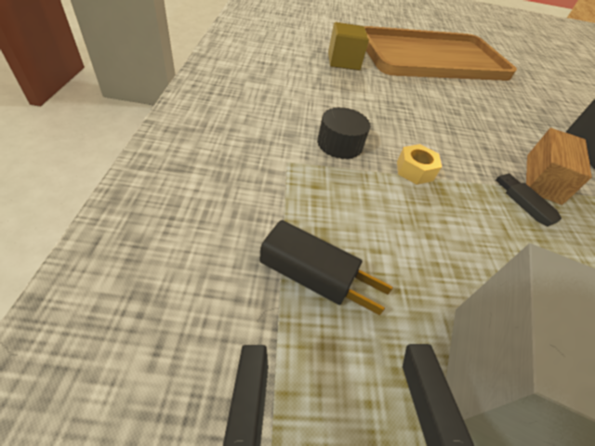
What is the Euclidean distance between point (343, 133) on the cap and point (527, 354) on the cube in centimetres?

around 16.7cm

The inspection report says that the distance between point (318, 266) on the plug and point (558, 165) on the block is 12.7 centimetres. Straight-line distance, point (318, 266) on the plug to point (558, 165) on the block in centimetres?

12.7cm

